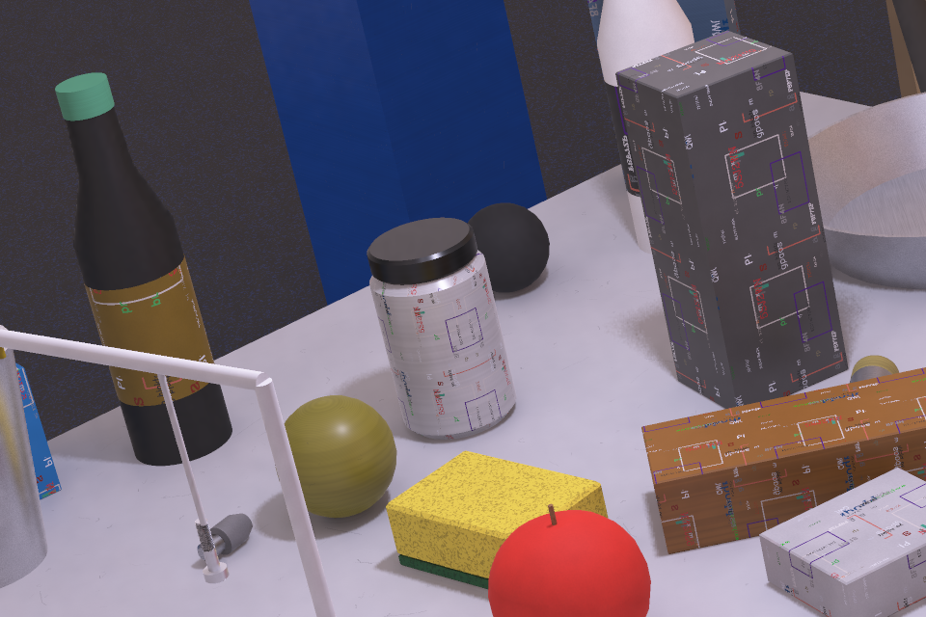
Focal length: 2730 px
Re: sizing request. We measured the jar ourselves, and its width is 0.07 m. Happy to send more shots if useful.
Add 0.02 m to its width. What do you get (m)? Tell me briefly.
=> That comes to 0.09 m.
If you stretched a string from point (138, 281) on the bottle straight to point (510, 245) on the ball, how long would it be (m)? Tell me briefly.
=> Straight line: 0.27 m.
